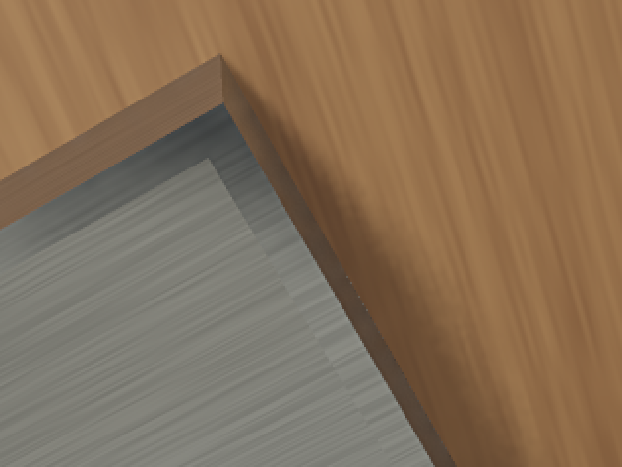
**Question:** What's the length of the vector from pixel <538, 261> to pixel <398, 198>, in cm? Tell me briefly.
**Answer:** Estimated: 3.7 cm.

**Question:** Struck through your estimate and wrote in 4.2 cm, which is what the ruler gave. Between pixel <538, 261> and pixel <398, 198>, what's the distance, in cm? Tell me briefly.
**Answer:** Straight line: 4.2 cm.

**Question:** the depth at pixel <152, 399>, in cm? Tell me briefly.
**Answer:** The camera is 28.7 cm from pixel <152, 399>.

